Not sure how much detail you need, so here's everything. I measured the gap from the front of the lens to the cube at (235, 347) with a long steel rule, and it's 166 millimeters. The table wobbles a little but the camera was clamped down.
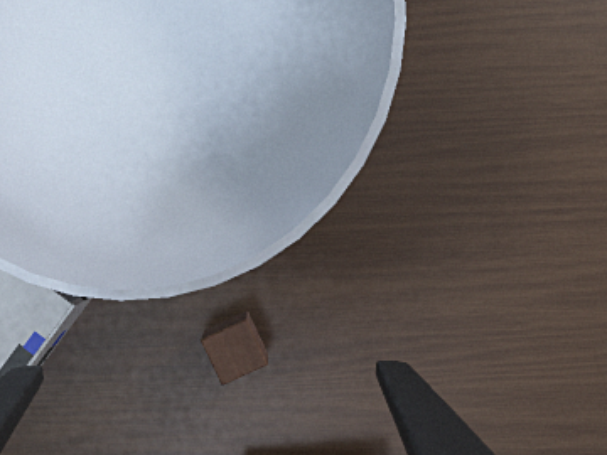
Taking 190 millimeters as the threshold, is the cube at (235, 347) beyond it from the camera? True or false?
False
